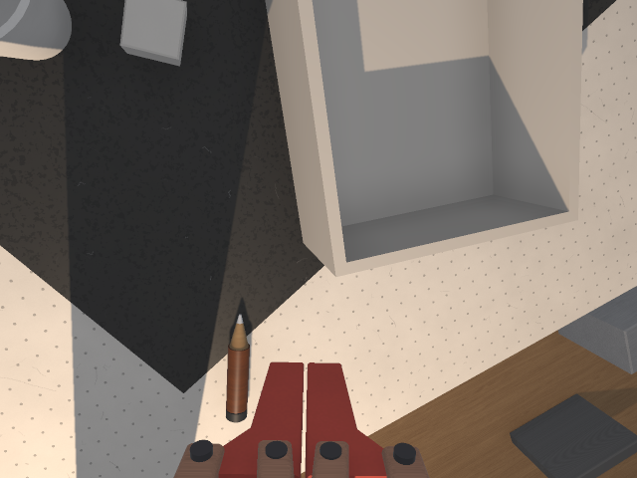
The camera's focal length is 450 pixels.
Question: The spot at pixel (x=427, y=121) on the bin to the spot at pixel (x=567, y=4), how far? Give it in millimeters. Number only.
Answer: 112

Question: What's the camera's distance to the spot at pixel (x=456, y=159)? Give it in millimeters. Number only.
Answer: 357

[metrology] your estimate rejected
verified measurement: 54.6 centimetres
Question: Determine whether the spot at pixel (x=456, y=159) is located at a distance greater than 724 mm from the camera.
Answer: No.

